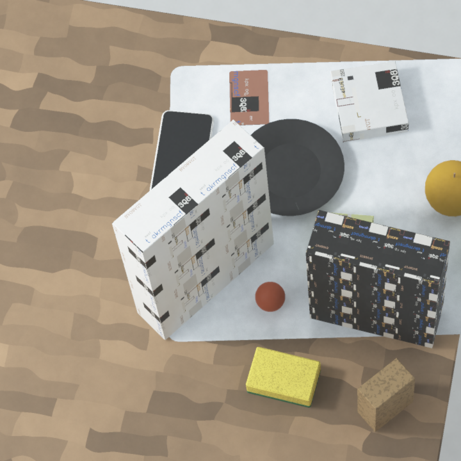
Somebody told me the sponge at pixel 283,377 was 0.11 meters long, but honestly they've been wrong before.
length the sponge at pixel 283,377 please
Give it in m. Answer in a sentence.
The overall length of the sponge at pixel 283,377 works out to 0.09 meters.
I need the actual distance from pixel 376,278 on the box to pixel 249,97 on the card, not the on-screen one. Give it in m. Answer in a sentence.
The straight-line distance between pixel 376,278 on the box and pixel 249,97 on the card is 0.44 meters.
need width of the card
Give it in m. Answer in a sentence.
The true width of the card is 0.05 meters.
